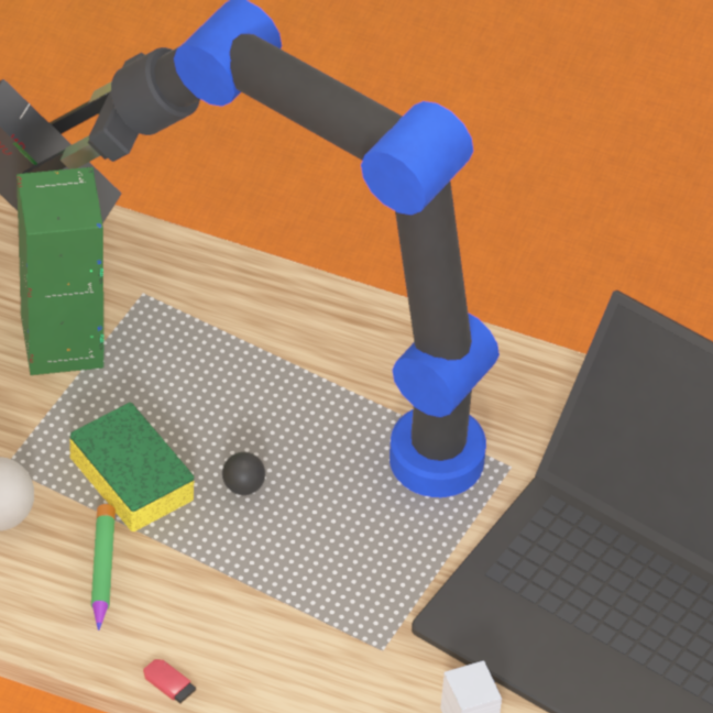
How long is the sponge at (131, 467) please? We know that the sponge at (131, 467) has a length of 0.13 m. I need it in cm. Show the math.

Physical size ≈ 13.0 cm, as given
No estimate is needed, so the answer is 13.0 cm.
